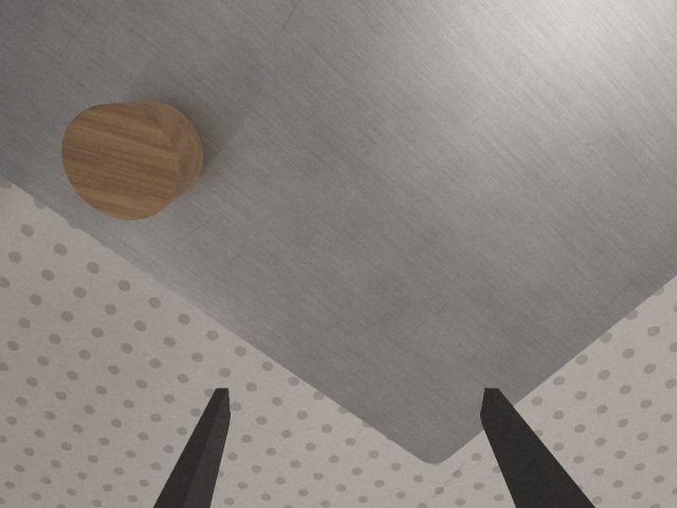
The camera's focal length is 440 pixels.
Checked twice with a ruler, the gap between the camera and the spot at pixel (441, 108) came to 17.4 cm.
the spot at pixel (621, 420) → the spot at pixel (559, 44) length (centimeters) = 19.1
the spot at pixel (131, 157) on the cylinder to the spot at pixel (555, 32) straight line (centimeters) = 16
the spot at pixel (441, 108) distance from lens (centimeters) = 17.4
